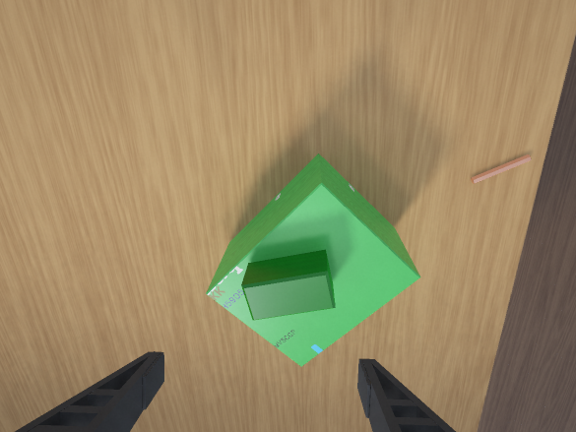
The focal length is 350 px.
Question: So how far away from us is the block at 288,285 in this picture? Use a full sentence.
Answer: The block at 288,285 sits 194 millimeters from the camera.

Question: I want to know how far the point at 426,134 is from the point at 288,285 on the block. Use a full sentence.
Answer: The Euclidean distance from the point at 288,285 on the block to the point at 426,134 measures 155 millimeters.

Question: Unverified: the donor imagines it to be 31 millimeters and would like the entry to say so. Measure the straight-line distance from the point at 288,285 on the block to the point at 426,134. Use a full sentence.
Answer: The point at 288,285 on the block and the point at 426,134 are 155 millimeters apart.

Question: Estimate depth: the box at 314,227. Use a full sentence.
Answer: The box at 314,227 sits 210 millimeters from the camera.

